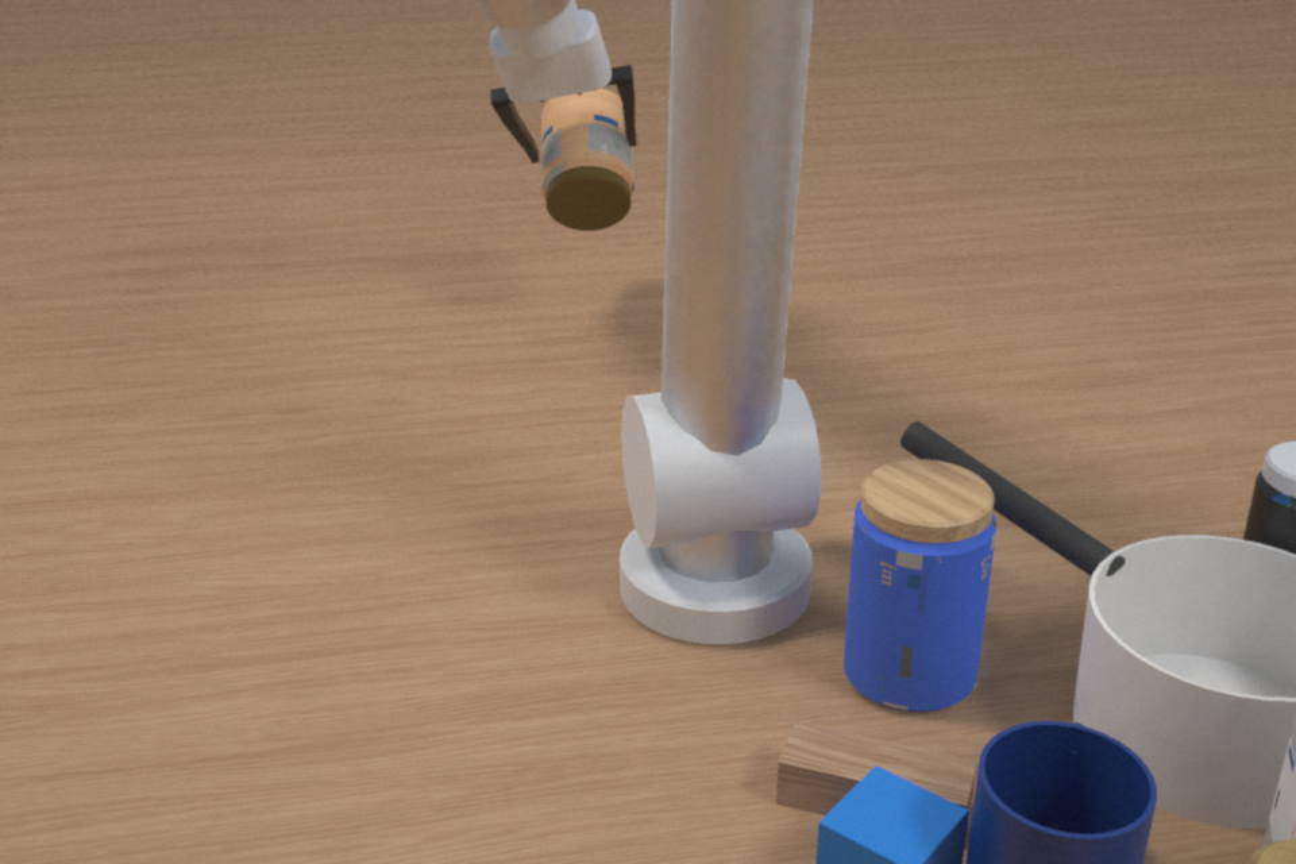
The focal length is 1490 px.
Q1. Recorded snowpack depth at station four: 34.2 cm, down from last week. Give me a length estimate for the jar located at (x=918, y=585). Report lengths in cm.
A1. Roughly 16 cm

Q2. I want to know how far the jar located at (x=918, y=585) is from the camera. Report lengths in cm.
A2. Roughly 90.1 cm

